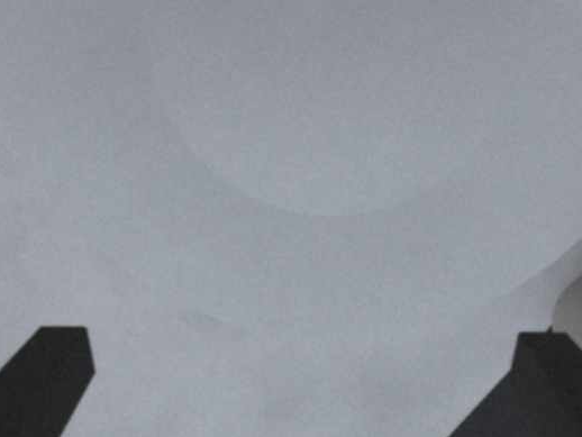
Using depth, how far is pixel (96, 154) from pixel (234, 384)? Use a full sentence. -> A straight line from pixel (96, 154) to pixel (234, 384) would be 0.135m long.
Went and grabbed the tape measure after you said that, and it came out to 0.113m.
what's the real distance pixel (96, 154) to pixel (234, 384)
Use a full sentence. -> In the real scene, pixel (96, 154) and pixel (234, 384) are separated by 0.113m, point to point.
